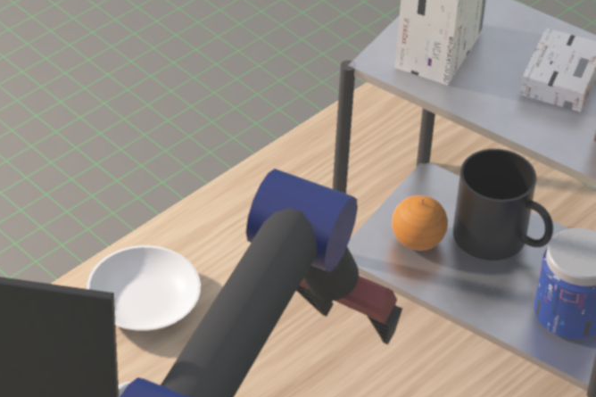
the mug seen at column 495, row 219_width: 0.1 m.
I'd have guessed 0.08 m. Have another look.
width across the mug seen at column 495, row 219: 0.1 m.
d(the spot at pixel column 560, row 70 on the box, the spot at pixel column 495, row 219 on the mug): 0.26 m.
